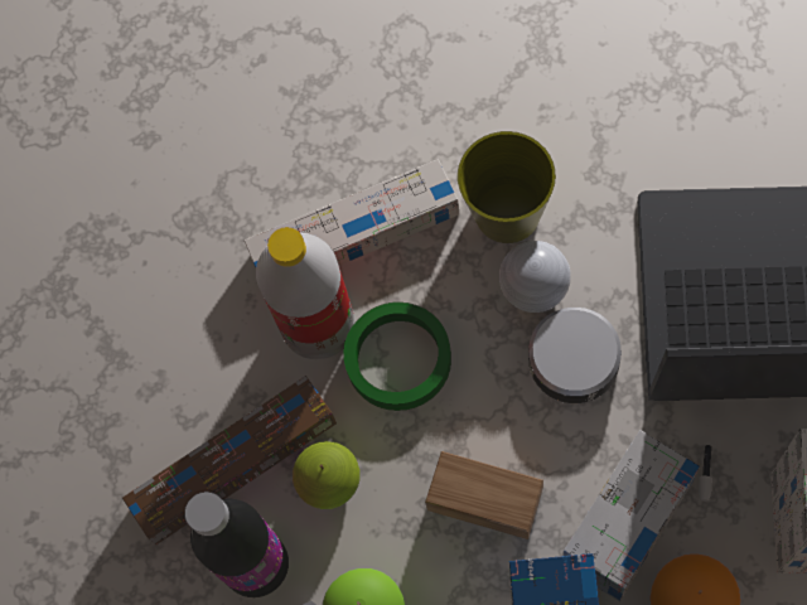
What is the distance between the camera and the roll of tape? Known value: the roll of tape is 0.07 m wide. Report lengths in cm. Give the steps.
Actual span = 7.0 cm (your figure)
Endpoints: (345, 369), (449, 343)
Apparent span = √((449 − 345)² + (369 − 343)²) = 107 px
Focal length ≈ 1570 px
Depth = focal length × actual span / apparent span = 1570 × 7.0 / 107 = 102.7 cm
